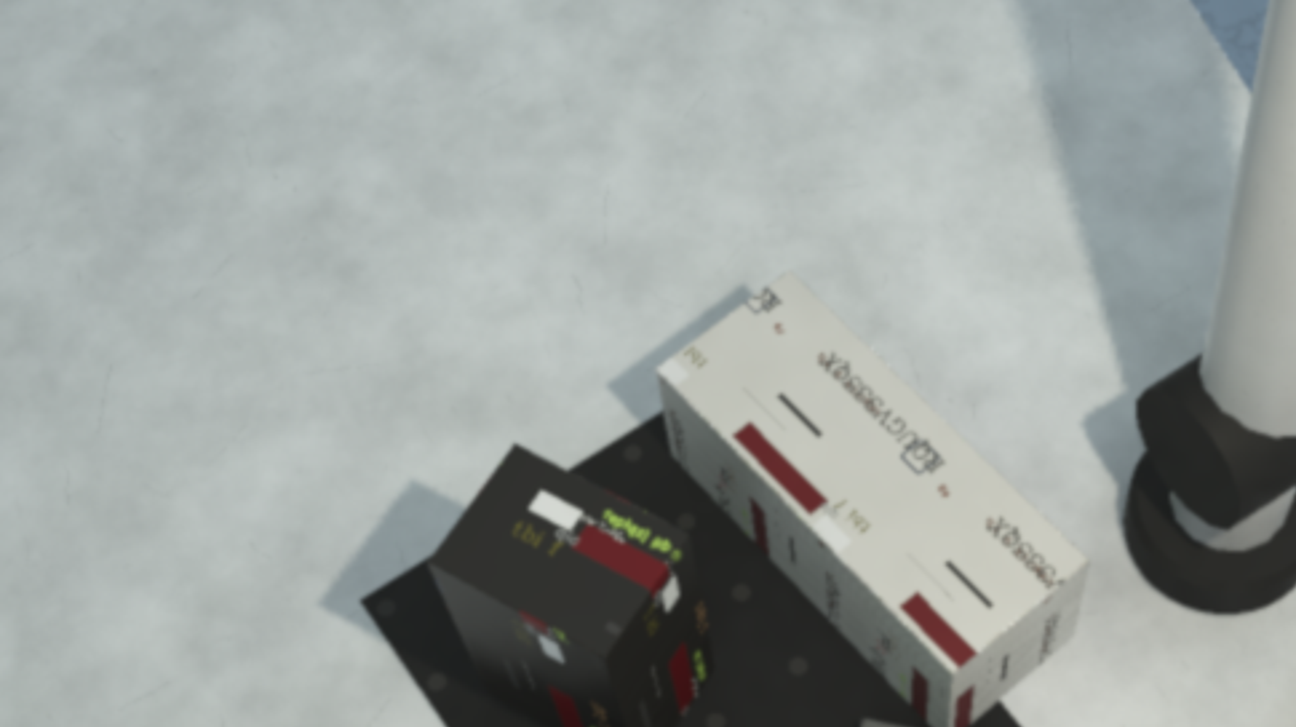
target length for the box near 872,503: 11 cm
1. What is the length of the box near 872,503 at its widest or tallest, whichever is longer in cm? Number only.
22.5
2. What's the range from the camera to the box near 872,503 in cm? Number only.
96.2
